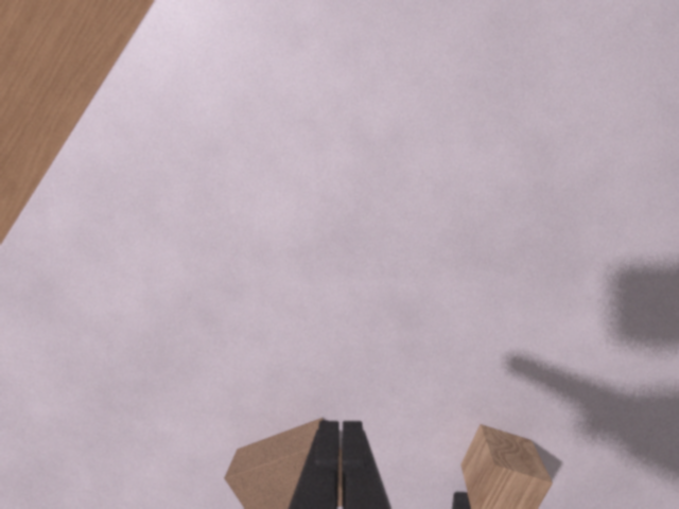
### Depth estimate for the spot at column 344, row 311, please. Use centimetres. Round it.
Around 26 centimeters.

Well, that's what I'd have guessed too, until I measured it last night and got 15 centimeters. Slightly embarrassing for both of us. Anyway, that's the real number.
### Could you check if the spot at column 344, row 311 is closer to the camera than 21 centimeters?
Yes.

